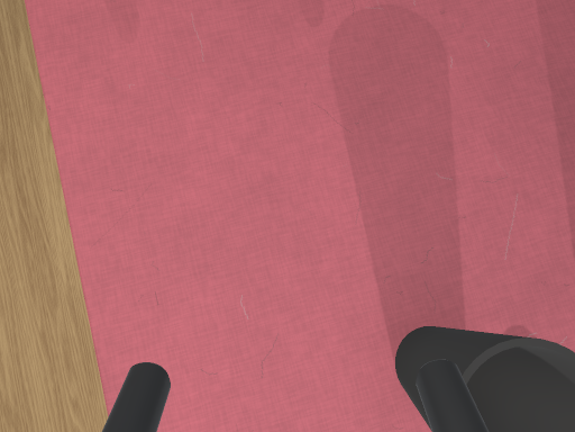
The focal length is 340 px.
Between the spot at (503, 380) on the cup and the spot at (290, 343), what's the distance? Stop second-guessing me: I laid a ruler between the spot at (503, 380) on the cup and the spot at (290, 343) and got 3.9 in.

3.9 in

